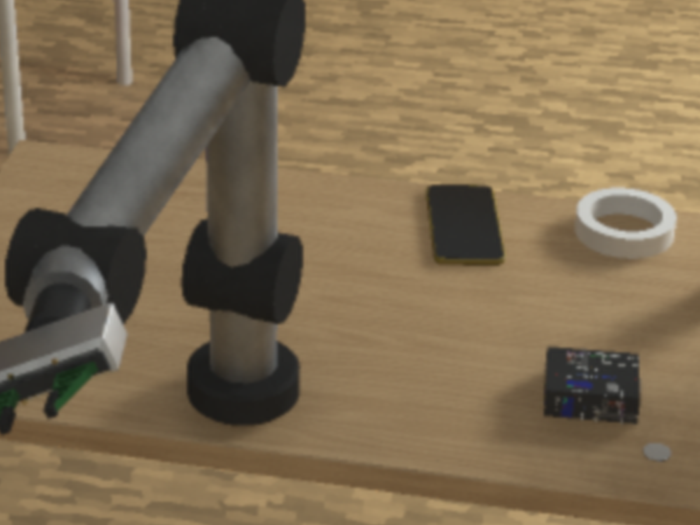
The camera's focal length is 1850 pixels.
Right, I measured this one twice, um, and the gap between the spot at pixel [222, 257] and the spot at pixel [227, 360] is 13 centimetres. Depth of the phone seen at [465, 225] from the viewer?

235 centimetres

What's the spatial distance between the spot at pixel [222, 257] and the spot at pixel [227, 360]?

13 centimetres

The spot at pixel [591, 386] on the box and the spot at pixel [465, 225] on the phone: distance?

39 centimetres

